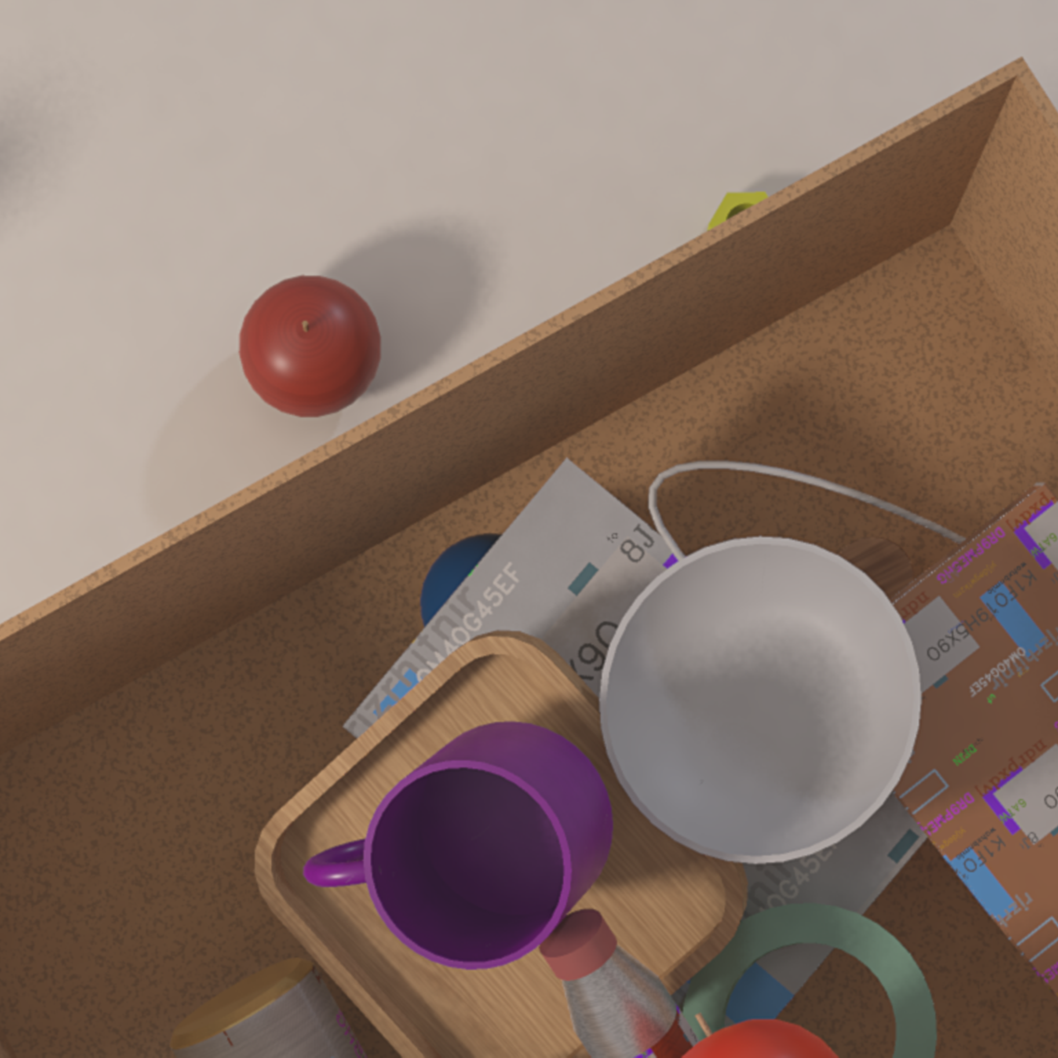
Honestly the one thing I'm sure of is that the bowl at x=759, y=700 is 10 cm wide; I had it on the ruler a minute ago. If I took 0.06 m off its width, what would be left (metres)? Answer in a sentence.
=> That would be 0.04 m.
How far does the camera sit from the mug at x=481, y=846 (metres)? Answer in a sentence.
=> The distance between the lens and the mug at x=481, y=846 is 1.06 m.
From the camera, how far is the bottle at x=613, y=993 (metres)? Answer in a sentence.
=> Measured from the camera, the bottle at x=613, y=993 is 1.02 m away.
